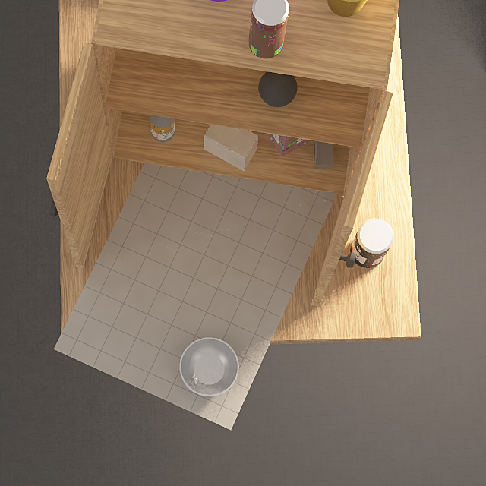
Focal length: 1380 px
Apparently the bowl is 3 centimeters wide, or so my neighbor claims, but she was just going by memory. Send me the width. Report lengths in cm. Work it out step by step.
Depth ≈ 253.7 cm
Edges: (183, 380), (235, 353)
Size in pixels = √((235 - 183)² + (380 - 353)²) = 59 px
Actual size = depth · size in pixels / focal length = 253.7 · 59 / 1380 = 10.8 cm
